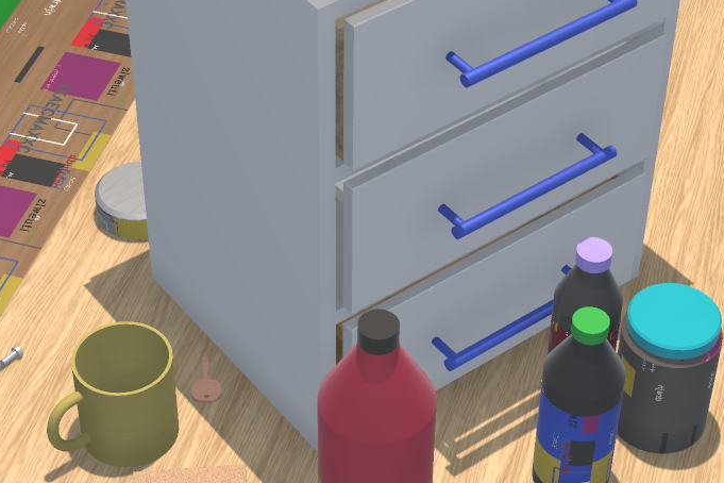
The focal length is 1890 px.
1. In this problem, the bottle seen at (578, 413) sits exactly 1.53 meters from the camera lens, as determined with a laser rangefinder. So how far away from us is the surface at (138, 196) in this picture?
Around 1.84 meters
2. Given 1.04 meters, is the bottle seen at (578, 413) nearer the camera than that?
No
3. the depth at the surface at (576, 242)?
Around 1.69 meters
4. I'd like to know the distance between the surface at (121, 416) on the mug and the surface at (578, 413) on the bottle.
Around 0.38 meters
